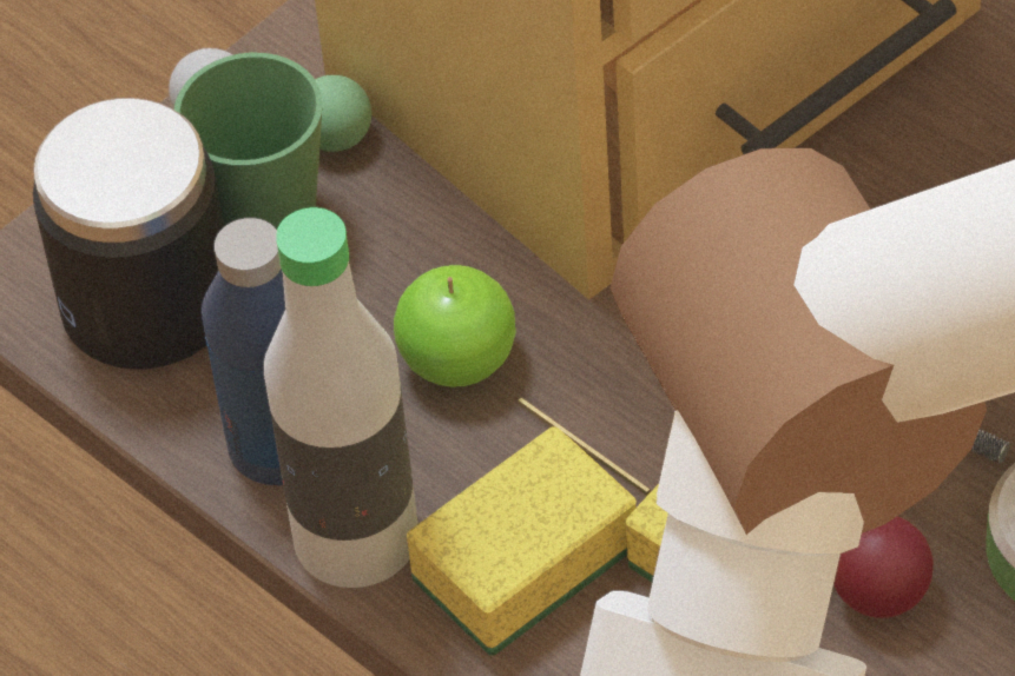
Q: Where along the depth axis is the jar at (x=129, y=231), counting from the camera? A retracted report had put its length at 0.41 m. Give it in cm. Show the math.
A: Physical span ≈ 13.6 cm
Endpoints: (102, 101), (166, 364)
Span in pixels = √((166 − 102)² + (364 − 101)²) = 271 px
Focal length ≈ 3640 px
Distance = focal length × physical span ÷ span in pixels = 3640 × 13.6 ÷ 271 = 182.7 cm
